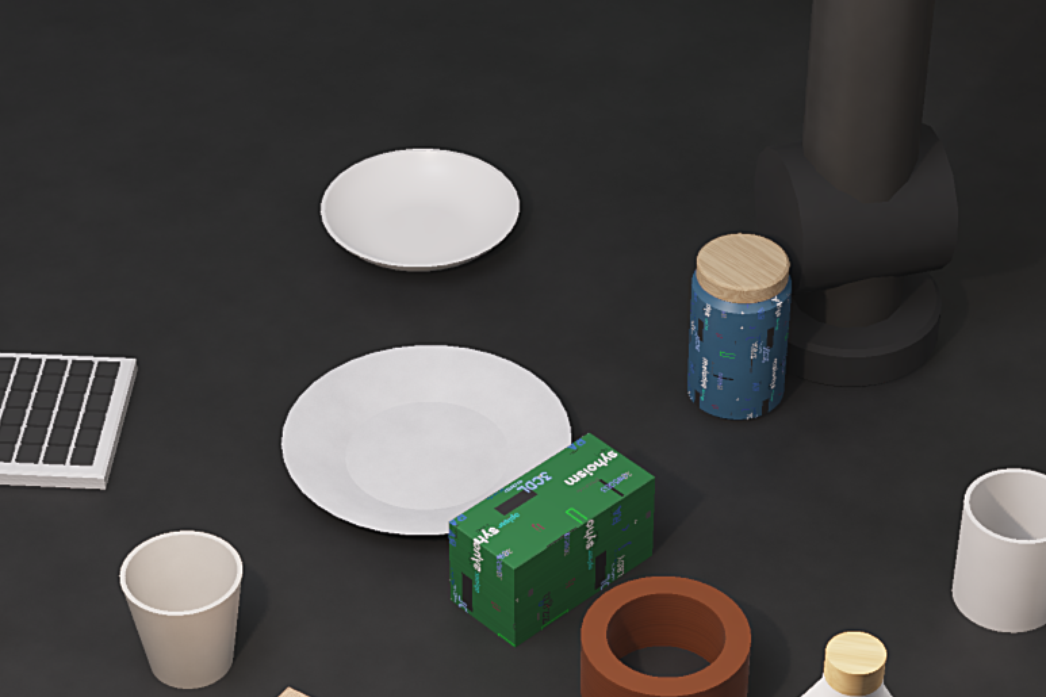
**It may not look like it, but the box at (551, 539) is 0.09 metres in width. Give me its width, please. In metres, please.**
0.09 metres wide.

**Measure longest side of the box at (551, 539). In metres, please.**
0.15 metres.

